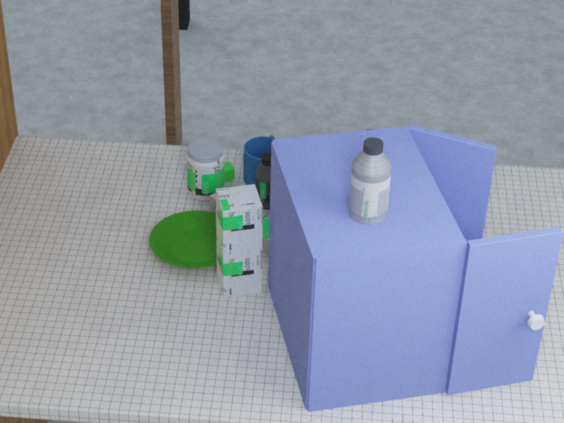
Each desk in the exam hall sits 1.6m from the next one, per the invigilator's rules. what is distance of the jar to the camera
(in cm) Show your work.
Physical span ≈ 12.5 cm
Endpoints: (204, 138), (206, 200)
Span in pixels = √((206 - 204)² + (200 - 138)²) = 62 px
Focal length ≈ 1220 px
Depth = focal length · physical span / span in pixels = 1220 · 12.5 / 62 = 246.0 cm
